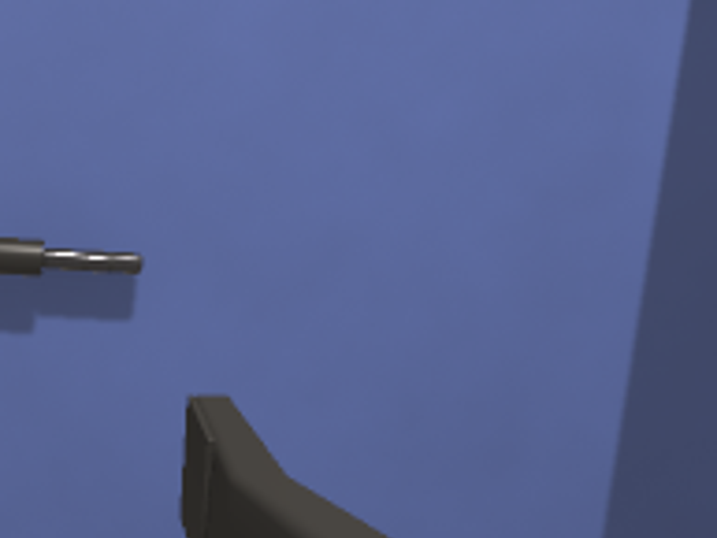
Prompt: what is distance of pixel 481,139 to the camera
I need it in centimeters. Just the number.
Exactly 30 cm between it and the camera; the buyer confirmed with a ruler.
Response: 30

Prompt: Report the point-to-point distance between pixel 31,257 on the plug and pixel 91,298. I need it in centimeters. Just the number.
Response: 2.7

